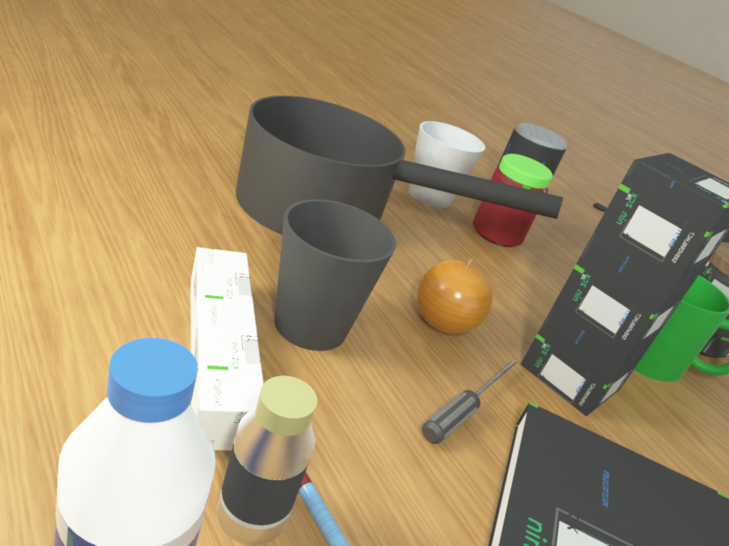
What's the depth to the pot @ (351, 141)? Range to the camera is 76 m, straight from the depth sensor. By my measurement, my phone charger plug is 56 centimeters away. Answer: About 76 centimeters, going by the photo. Is 76 m a typo?
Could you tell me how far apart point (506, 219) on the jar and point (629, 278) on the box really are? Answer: 27.1 centimeters
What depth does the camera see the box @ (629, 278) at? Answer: 49.7 centimeters
